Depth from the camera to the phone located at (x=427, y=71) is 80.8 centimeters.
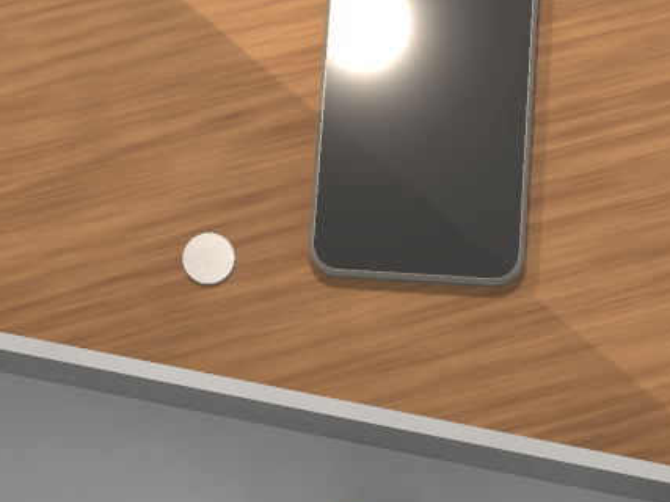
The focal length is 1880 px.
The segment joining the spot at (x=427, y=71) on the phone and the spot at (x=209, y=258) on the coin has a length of 12.3 centimeters.
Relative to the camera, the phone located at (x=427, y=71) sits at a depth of 80.8 centimeters.
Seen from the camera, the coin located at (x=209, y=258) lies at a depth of 80.3 centimeters.
